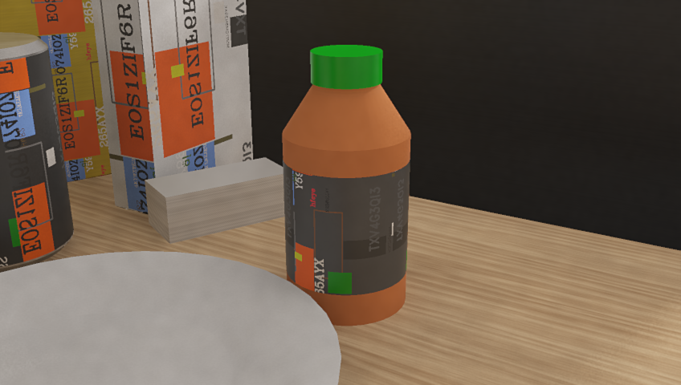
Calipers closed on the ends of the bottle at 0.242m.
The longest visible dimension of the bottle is 0.242m.
